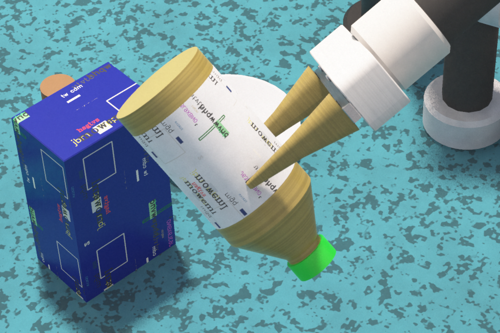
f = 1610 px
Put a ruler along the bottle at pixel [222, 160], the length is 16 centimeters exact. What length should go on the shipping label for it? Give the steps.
True size = 16.0 cm (as stated)
Answer: 16.0 cm
